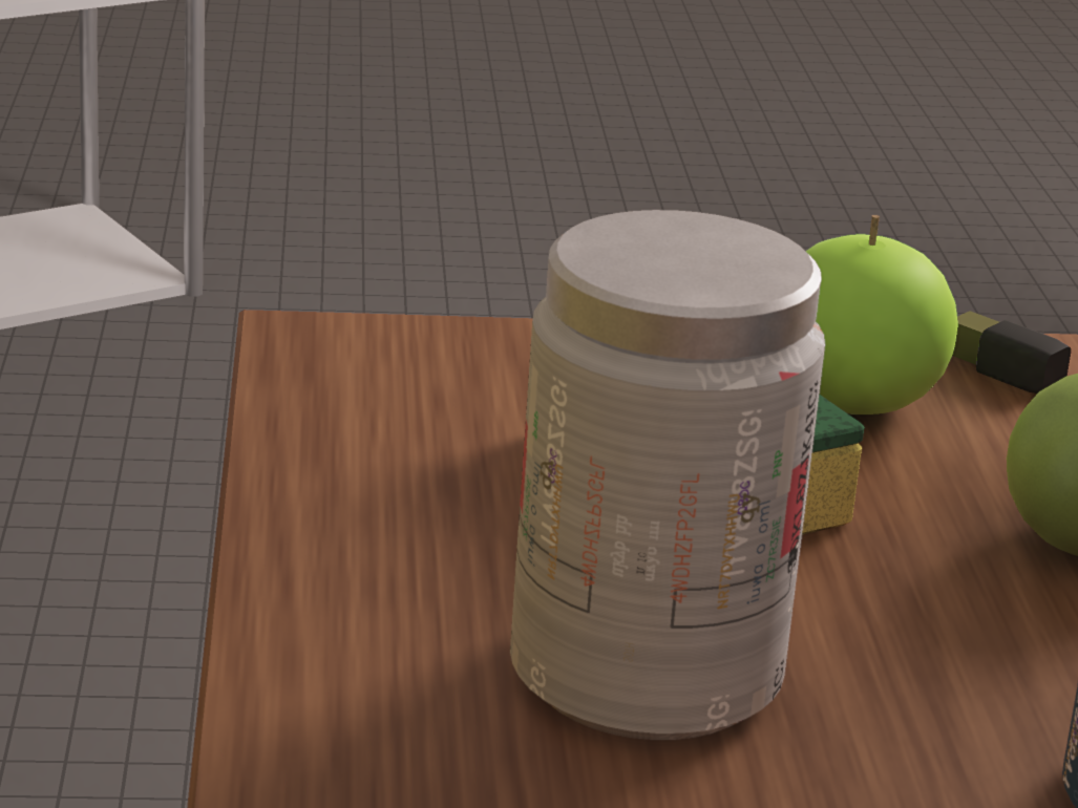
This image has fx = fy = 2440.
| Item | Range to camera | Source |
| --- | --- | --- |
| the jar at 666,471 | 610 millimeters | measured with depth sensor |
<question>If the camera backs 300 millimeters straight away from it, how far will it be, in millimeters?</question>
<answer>910</answer>
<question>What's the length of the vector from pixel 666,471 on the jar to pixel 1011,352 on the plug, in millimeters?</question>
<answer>291</answer>
